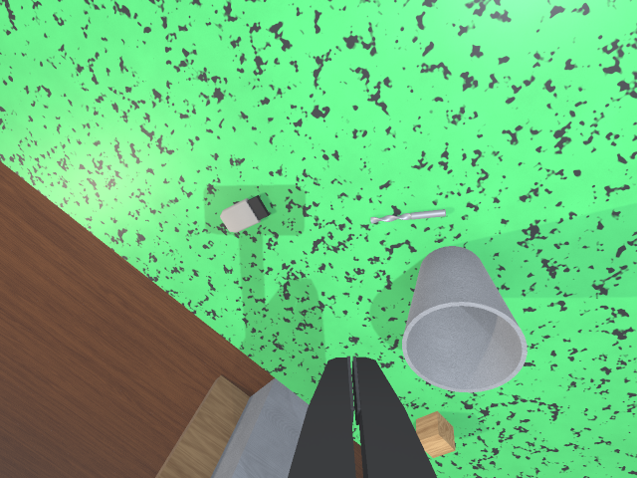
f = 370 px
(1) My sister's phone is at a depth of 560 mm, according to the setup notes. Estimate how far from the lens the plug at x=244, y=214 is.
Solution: roughly 343 mm
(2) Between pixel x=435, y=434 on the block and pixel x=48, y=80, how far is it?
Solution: roughly 508 mm
